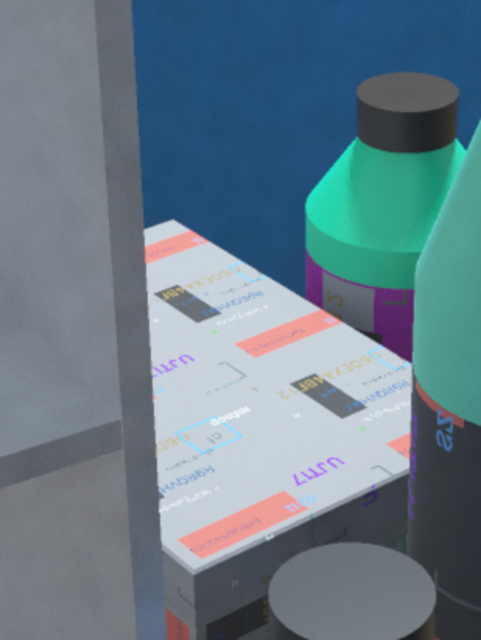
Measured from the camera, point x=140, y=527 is 33 cm away.
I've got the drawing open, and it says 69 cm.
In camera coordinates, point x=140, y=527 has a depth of 69 cm.
